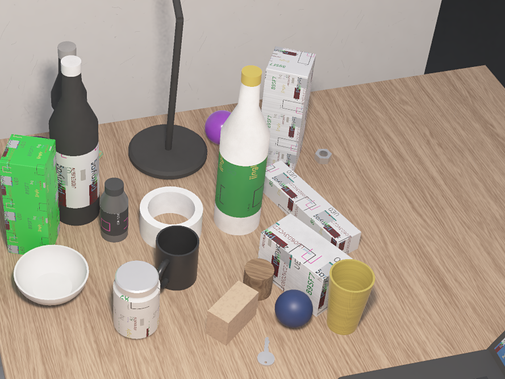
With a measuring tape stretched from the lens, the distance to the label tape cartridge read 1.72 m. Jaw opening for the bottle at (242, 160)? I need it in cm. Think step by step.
Depth ≈ 160.7 cm
Endpoints: (219, 147), (267, 153)
Span in pixels = √((267 − 219)² + (153 − 147)²) = 48 px
Focal length ≈ 1050 px
True span = depth × span in pixels ÷ focal length = 160.7 × 48 ÷ 1050 = 7.3 cm
